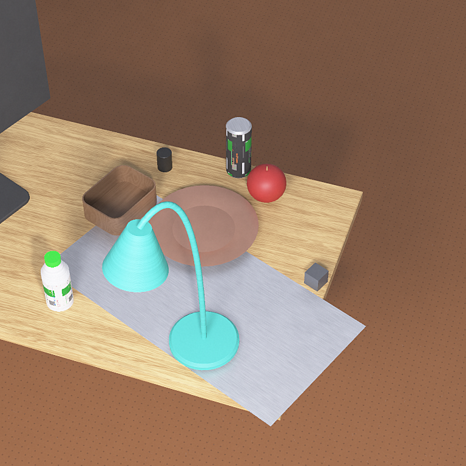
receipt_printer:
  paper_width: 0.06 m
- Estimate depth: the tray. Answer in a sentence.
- The tray is at a depth of 2.41 m.
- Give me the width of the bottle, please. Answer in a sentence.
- Measured across, the bottle comes to 0.05 m.
